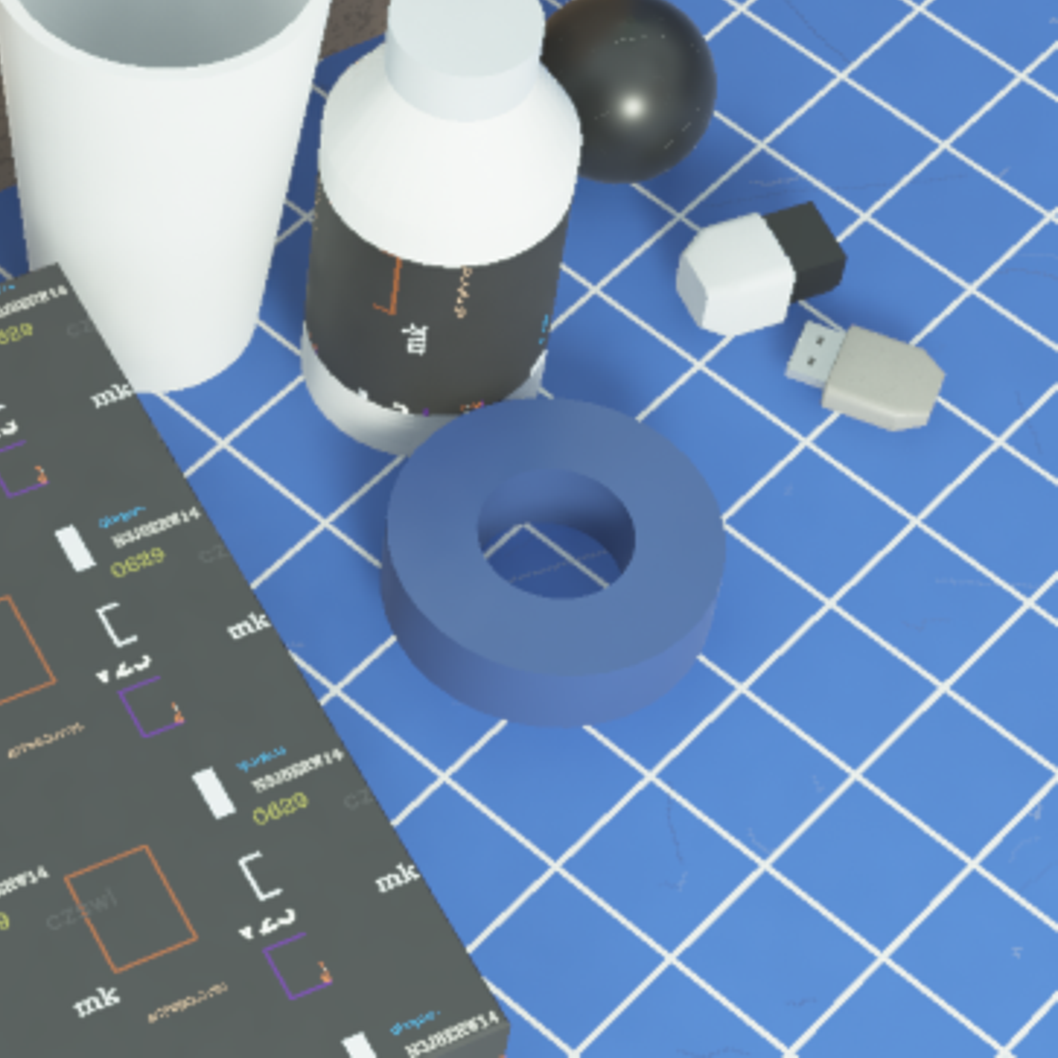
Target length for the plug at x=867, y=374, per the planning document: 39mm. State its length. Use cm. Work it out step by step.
Distance from the camera ≈ 87.0 cm
Edge pixels: (793, 349), (933, 399)
Span in the image = √((933 - 793)² + (399 - 349)²) = 149 px
Focal length ≈ 4110 px
True span = distance from the camera × span in the image / focal length = 87.0 × 149 / 4110 = 3.2 cm
